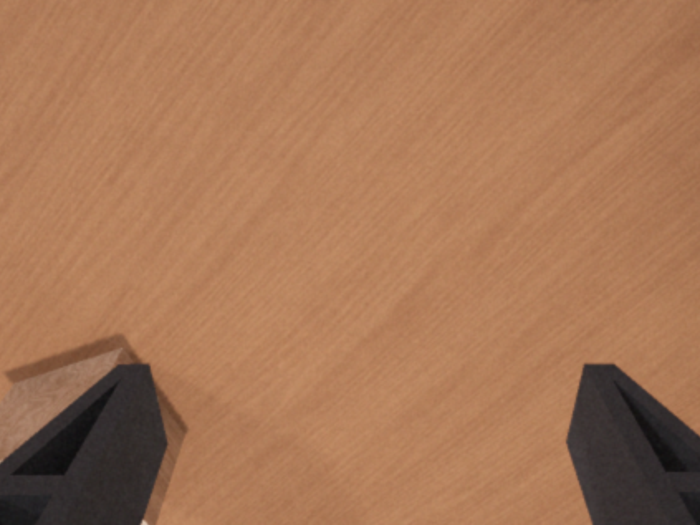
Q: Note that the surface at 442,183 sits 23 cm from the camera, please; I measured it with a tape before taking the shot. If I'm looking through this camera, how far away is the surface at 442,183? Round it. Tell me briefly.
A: It's 23 cm away.
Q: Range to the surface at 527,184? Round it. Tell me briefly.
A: 23 cm from the camera.
